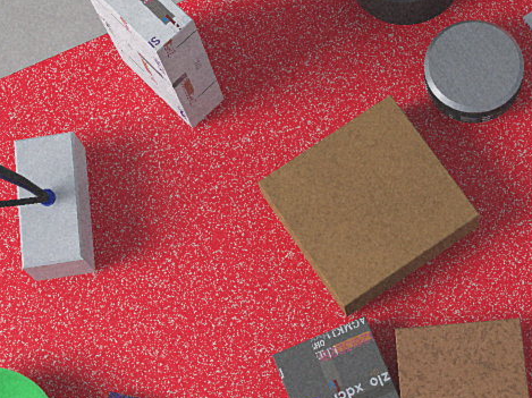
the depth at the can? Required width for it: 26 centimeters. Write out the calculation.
Actual size: about 8.3 cm
Edges: (424, 71), (523, 71)
Apparent size = 523 - 424 = 99 px
Focal length: about 1470 px
Depth = focal length * actual size / apparent size = 1470 * 8.3 / 99 = 123.2 cm
